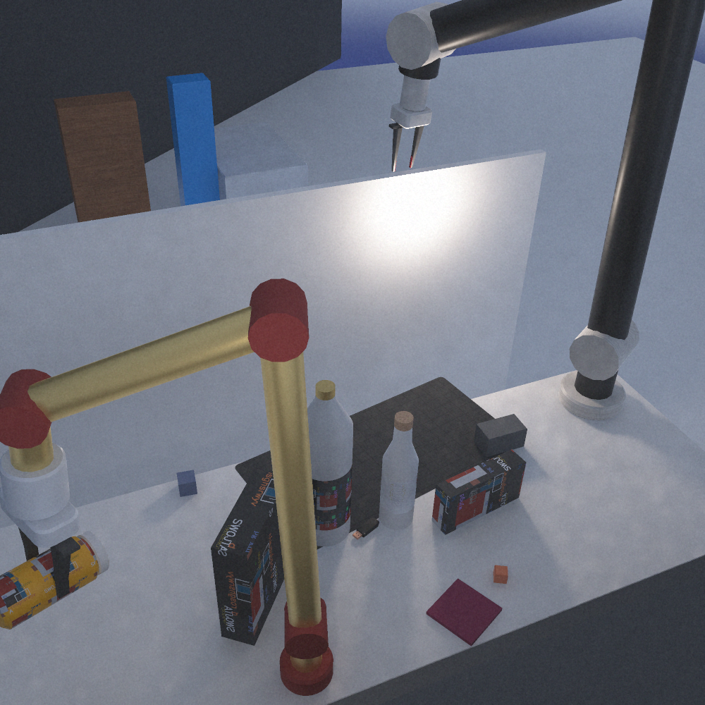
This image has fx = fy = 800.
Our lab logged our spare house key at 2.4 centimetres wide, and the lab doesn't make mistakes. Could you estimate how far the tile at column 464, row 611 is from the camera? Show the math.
Actual size ~ 8.4 cm
Opposite edges: (441, 595), (486, 627)
Apparent size = sqrt((486 - 441)**2 + (627 - 595)**2) = 55 px
Depth = focal length * actual size / apparent size = 800 * 8.4 / 55 = 122.2 cm
